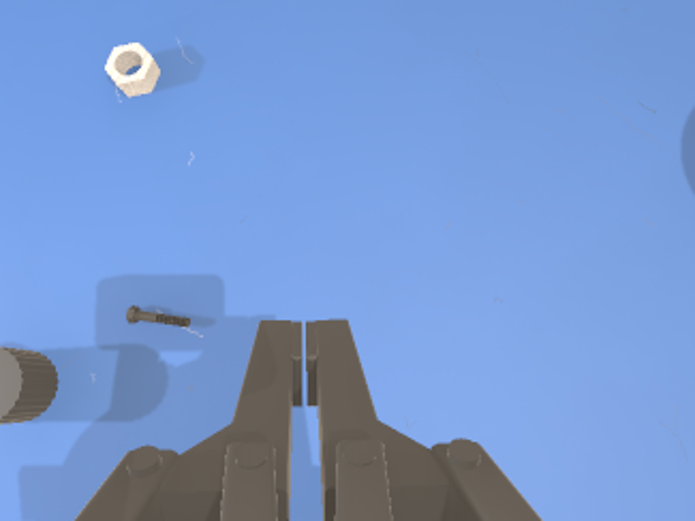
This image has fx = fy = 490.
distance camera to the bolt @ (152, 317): 19.1cm
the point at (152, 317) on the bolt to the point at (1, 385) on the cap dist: 5.6cm
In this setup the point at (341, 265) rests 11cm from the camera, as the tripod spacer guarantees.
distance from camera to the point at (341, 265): 11cm
